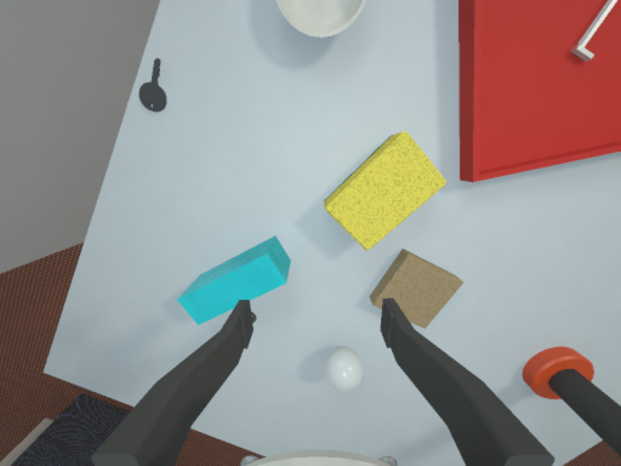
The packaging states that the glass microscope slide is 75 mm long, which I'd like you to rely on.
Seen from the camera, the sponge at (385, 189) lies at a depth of 236 mm.
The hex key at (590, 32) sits 217 mm from the camera.
